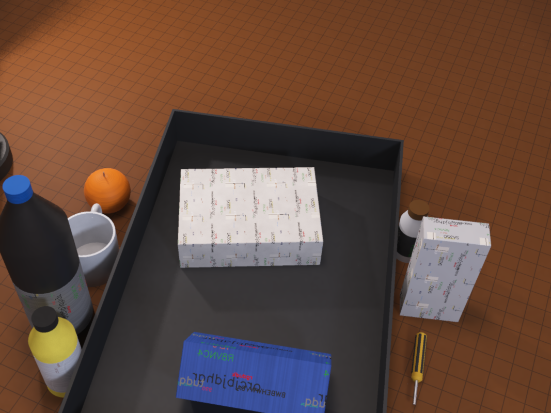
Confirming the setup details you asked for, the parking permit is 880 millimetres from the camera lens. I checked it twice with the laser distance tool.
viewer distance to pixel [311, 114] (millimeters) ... 1367
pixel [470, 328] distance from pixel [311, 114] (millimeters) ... 509
